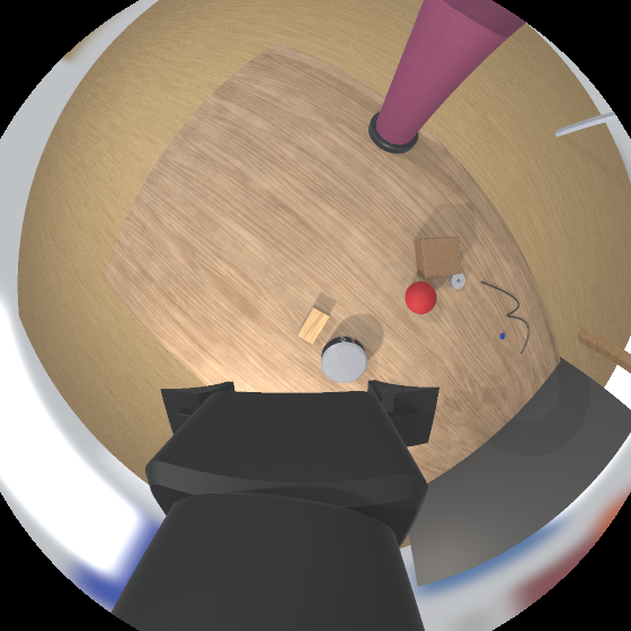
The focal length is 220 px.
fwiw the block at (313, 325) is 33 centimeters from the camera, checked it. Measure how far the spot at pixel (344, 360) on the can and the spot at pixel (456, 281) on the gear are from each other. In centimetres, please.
Taking depth into account, the spot at pixel (344, 360) on the can and the spot at pixel (456, 281) on the gear are 21.7 centimetres apart.
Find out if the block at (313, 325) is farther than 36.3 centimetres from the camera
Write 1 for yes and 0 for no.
0
